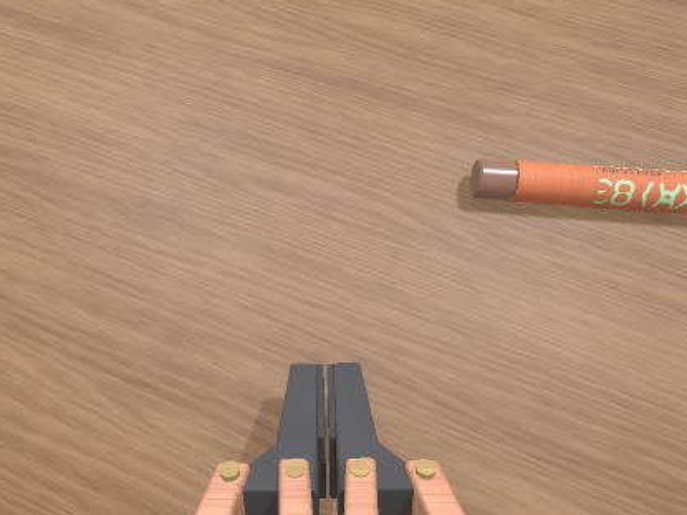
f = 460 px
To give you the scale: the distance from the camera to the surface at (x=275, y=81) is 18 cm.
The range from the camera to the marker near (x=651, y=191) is 15 cm.
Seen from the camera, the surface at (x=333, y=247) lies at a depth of 16 cm.
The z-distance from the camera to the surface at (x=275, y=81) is 18 cm.
